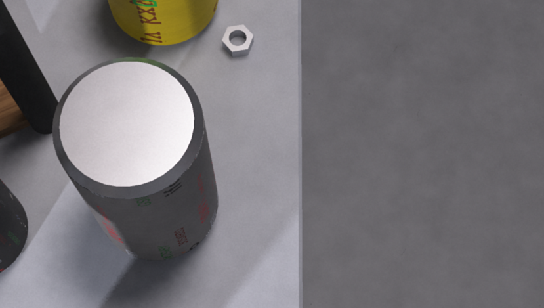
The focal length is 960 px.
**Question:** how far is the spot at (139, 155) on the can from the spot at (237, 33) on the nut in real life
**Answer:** ~17 centimetres

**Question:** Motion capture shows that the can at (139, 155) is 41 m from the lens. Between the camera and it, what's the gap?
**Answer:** Roughly 40.9 centimetres. The 41 m figure must have the wrong number or unit.

